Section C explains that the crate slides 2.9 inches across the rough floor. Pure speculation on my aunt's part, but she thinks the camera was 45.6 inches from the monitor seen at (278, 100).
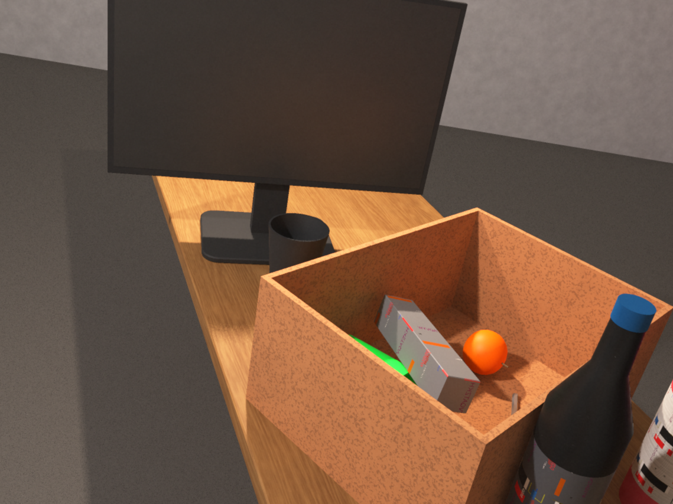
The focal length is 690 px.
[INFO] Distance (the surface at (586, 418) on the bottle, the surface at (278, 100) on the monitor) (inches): 26.8
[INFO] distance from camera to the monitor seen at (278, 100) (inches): 41.4
